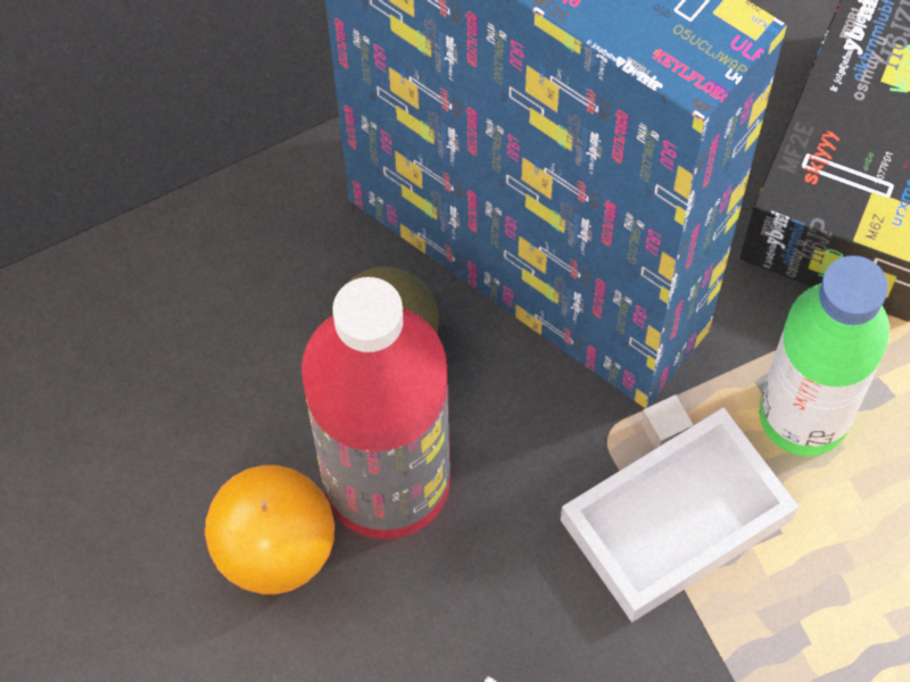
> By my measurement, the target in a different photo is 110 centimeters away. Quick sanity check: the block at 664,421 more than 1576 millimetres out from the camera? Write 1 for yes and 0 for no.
0
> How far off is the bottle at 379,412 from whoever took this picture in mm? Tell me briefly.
About 924 millimetres.
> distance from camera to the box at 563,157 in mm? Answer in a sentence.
It's 928 millimetres away.
